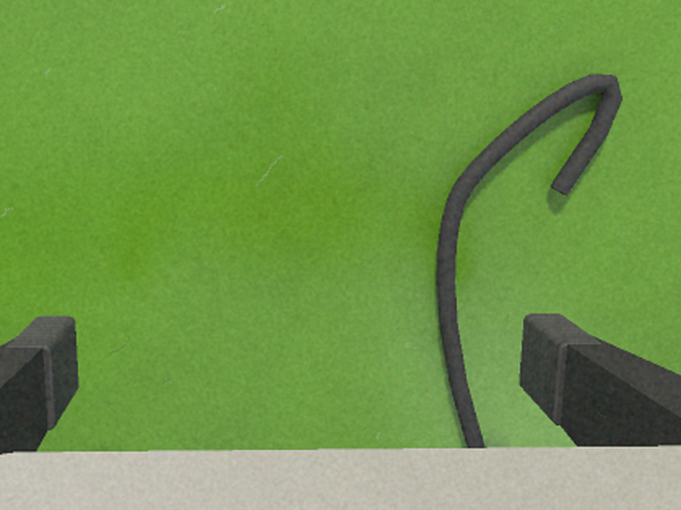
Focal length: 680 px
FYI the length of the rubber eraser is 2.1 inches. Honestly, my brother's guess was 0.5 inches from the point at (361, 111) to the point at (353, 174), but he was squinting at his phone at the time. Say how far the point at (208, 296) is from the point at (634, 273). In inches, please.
They're about 4.8 inches apart.

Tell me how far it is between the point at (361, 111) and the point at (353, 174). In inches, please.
That's roughly 0.7 inches.

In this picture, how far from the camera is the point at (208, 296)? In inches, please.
Close to 7.5 inches.

